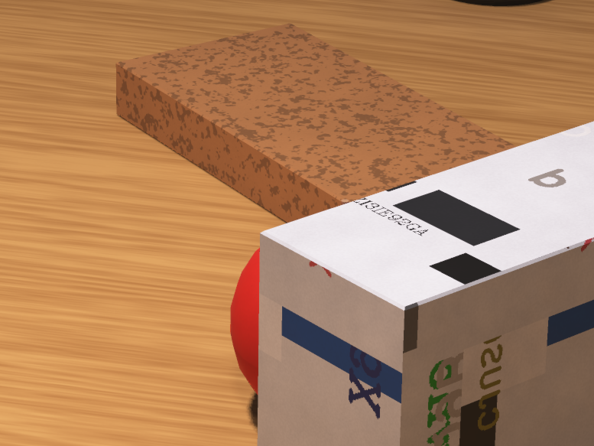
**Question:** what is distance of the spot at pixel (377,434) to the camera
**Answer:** Seen from the camera, the spot at pixel (377,434) lies at a depth of 0.846 meters.

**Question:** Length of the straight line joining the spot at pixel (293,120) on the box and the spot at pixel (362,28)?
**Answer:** A string stretched from the spot at pixel (293,120) on the box to the spot at pixel (362,28) would measure 0.173 meters.

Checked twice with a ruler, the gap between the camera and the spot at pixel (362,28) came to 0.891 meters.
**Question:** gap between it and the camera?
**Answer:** Measured from the camera, the spot at pixel (362,28) is 0.891 meters away.

